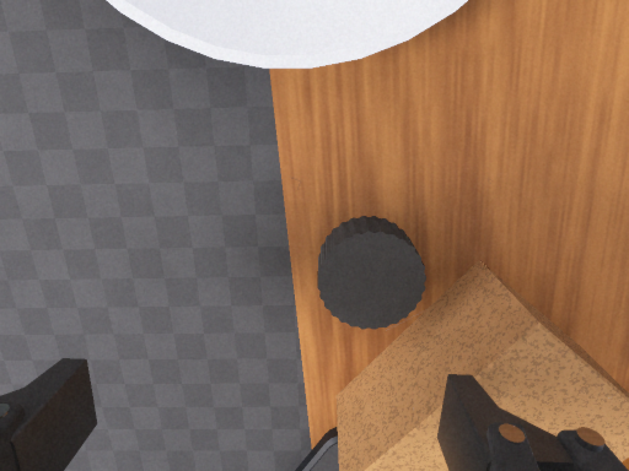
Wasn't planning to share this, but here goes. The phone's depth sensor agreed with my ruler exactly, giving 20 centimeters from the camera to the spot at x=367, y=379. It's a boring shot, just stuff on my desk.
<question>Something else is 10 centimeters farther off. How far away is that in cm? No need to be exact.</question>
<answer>That would be 30 centimeters.</answer>
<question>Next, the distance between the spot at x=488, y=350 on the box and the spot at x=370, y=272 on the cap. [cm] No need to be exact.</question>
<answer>It comes to 5 centimeters.</answer>
